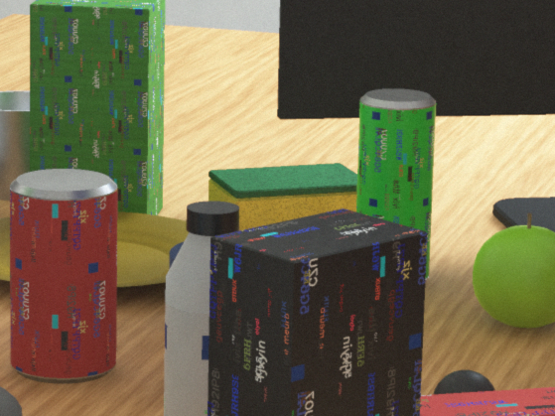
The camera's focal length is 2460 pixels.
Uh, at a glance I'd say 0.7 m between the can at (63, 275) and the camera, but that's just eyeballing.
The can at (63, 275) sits 1.5 m from the camera.
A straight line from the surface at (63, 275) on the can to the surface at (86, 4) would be 0.4 m long.
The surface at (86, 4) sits 1.8 m from the camera.
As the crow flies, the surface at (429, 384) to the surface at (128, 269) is 0.3 m.
